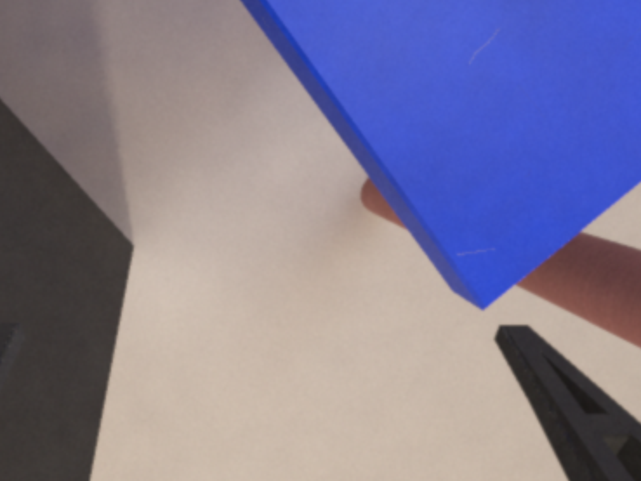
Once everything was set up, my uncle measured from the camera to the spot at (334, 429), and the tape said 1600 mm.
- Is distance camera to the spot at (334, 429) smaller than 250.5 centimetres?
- Yes.
